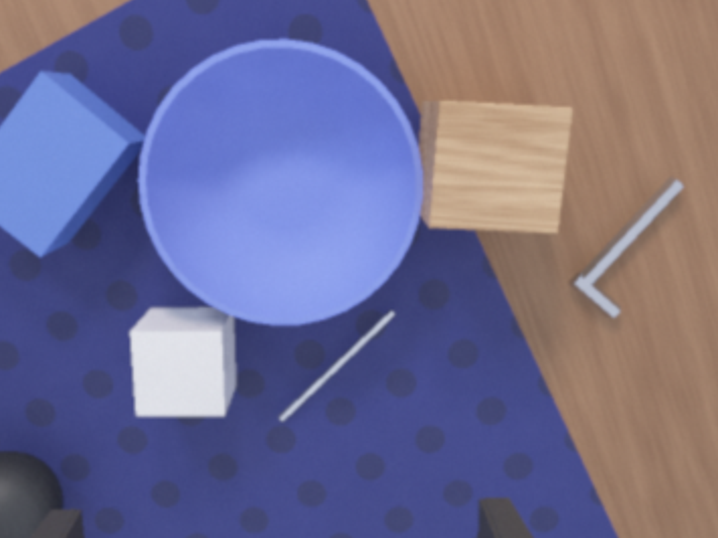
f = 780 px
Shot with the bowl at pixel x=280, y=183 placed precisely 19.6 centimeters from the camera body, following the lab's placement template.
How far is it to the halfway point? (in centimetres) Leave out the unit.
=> 9.8
